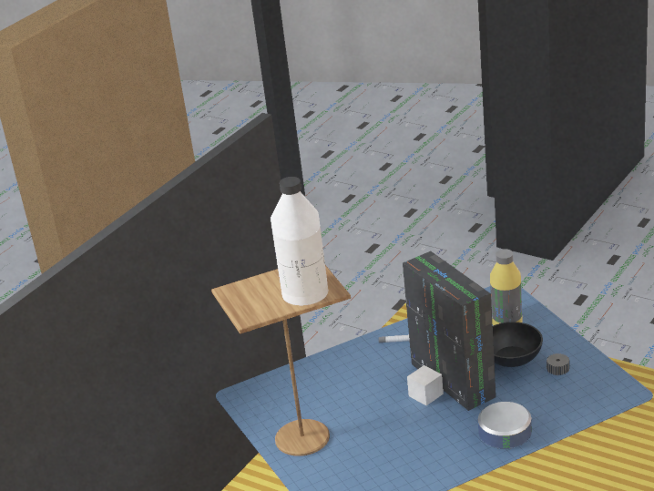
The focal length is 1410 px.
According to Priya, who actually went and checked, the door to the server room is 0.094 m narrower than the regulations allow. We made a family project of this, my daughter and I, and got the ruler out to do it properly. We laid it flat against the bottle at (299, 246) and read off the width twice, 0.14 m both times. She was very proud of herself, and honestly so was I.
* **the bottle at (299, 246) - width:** 0.14 m.
